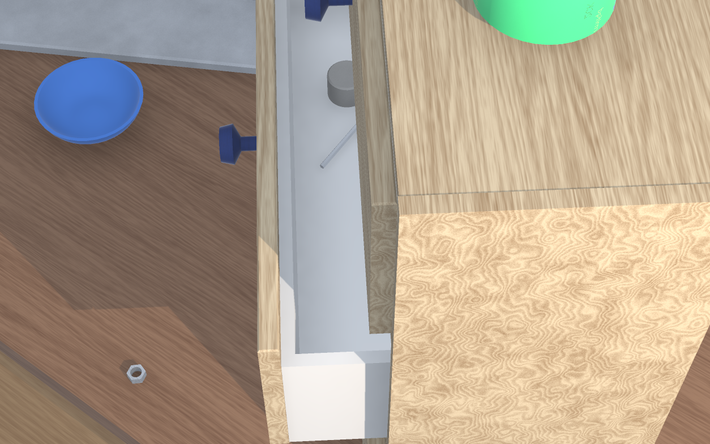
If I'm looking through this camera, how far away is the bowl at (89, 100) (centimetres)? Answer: About 113.1 cm.
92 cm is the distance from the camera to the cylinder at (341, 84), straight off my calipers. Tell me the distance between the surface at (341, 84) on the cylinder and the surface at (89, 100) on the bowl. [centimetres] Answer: About 31.1 cm.
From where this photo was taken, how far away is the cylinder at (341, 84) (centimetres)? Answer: 92 cm.
